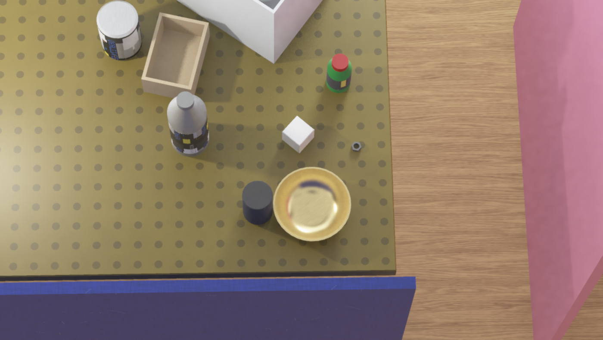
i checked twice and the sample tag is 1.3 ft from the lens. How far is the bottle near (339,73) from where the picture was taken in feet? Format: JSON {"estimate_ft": 10.3}
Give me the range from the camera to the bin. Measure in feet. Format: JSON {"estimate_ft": 10.6}
